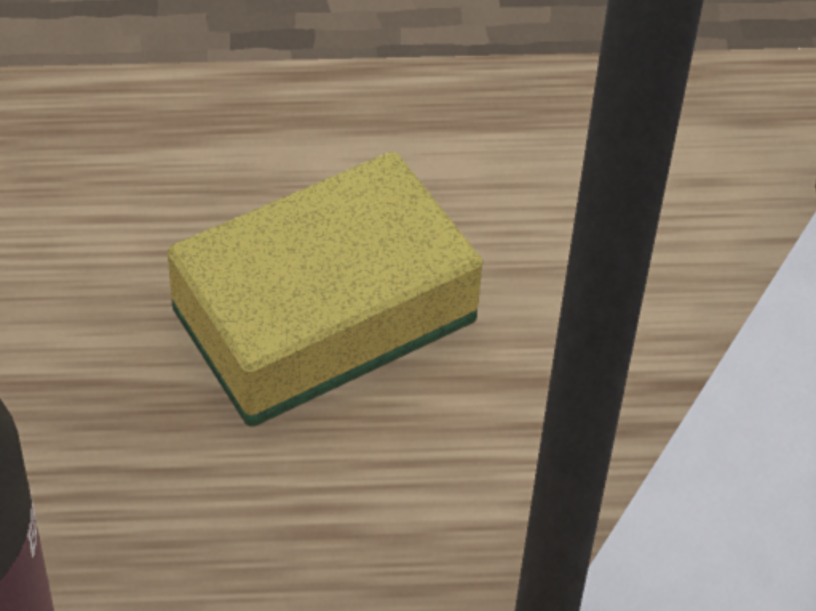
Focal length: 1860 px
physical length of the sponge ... 10 centimeters
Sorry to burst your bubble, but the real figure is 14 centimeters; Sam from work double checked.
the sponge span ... 14 centimeters
